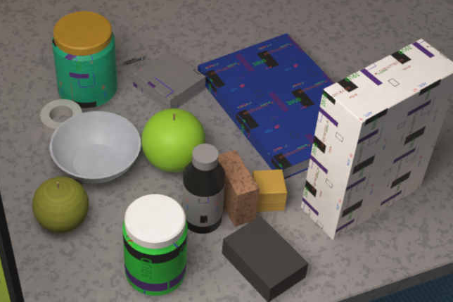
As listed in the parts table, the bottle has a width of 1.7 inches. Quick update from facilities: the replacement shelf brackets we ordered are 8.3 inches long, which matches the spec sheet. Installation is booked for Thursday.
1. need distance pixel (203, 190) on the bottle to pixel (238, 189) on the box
It comes to 1.8 inches.
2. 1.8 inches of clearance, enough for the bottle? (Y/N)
Y.
